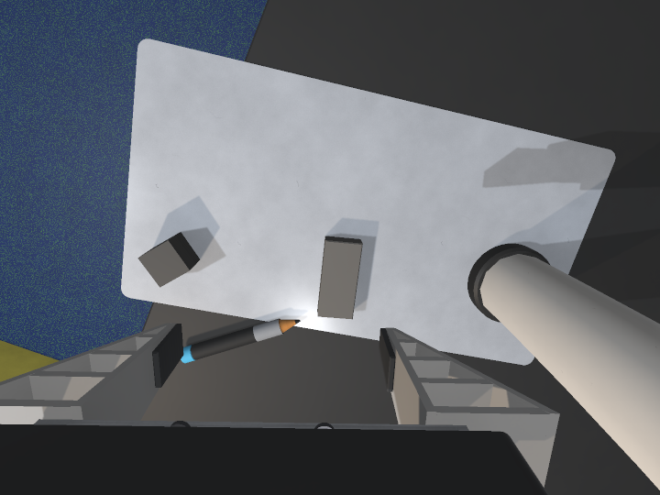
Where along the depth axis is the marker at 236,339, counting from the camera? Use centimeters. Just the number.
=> 41.4
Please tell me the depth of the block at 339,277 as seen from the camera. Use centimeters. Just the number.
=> 39.6
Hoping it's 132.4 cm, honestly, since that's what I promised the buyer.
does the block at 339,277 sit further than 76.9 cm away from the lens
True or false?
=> False
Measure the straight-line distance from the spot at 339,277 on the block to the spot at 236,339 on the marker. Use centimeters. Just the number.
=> 13.6
